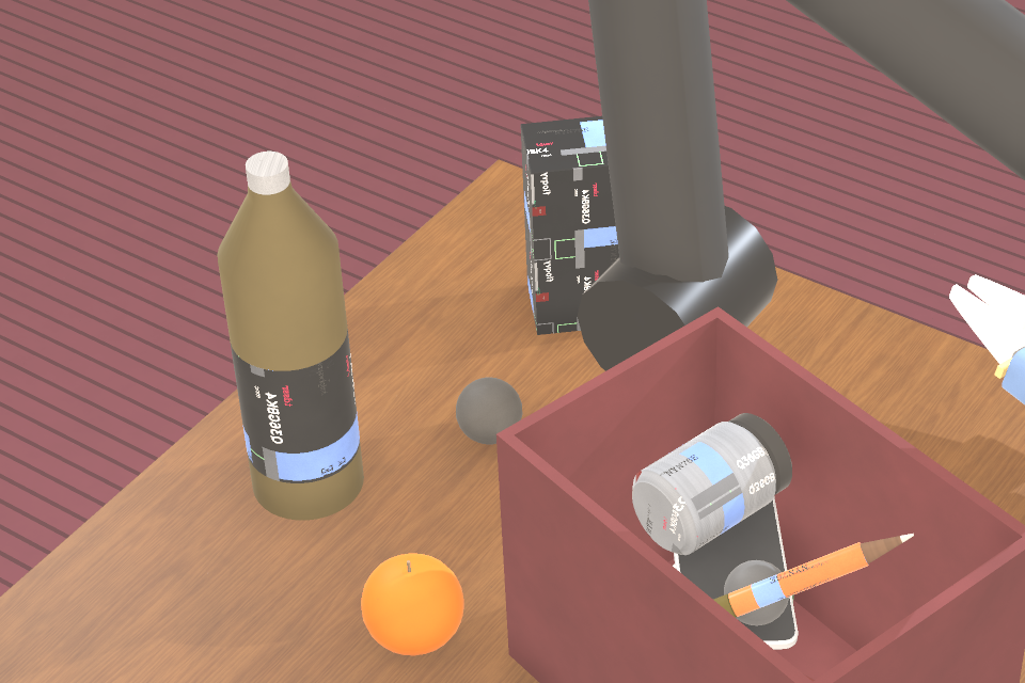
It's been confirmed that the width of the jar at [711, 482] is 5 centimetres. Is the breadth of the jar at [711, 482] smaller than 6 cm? yes
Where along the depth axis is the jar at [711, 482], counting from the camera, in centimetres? approximately 122 cm
